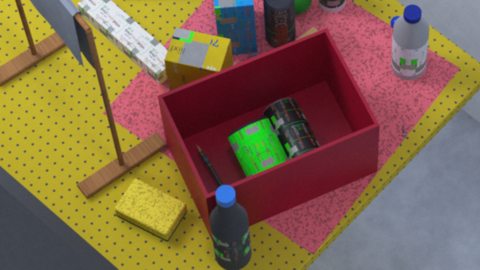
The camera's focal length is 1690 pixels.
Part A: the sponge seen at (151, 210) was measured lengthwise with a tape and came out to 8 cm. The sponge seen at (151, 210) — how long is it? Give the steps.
Real size ≈ 8.0 cm (given)
So the length is 8.0 cm.
